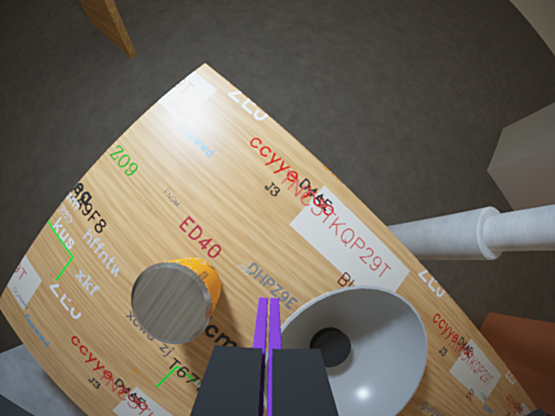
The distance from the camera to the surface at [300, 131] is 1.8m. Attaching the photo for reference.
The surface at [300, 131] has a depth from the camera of 1.8m.
